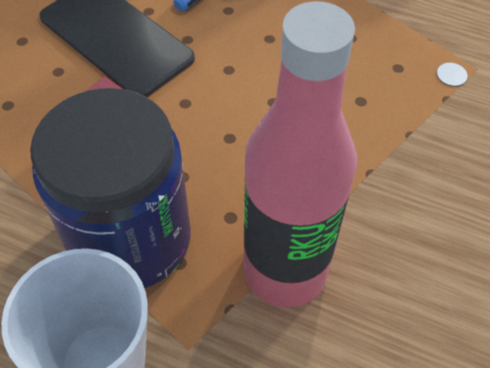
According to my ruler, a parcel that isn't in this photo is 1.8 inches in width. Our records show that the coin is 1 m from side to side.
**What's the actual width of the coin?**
1 m can't be right. It looks like about 1 inch.

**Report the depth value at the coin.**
22.3 inches

